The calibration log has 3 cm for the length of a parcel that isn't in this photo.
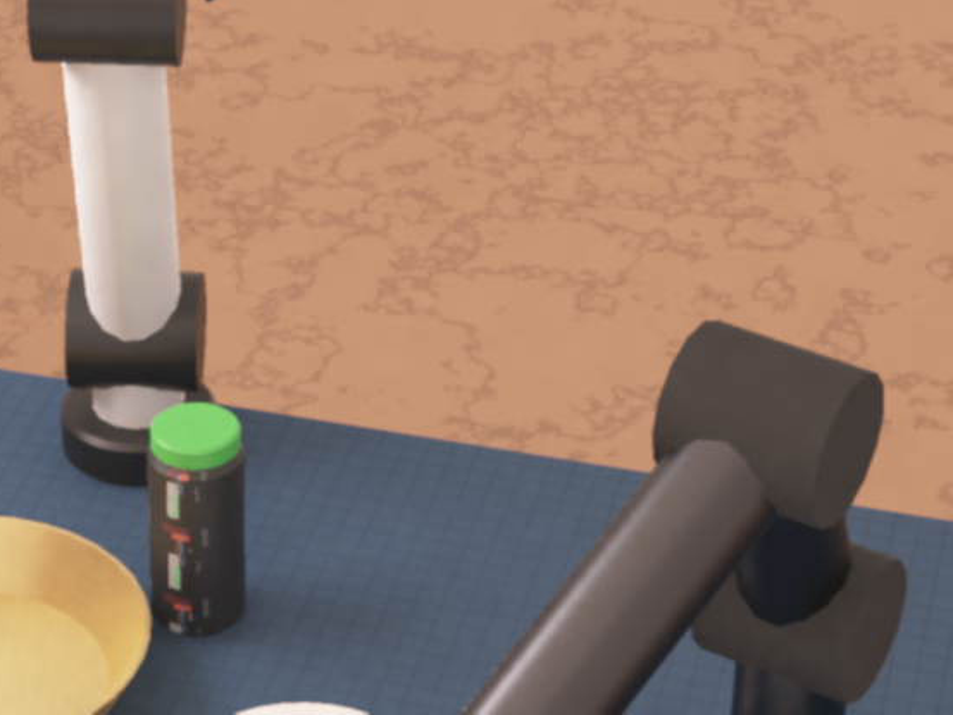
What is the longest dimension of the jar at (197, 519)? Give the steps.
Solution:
Distance from the camera ≈ 208.6 cm
Edges: (195, 404), (195, 636)
Span in pixels = 636 - 404 = 232 px
Focal length ≈ 3320 px
Physical span = distance from the camera × span in pixels / focal length = 208.6 × 232 / 3320 = 14.6 cm
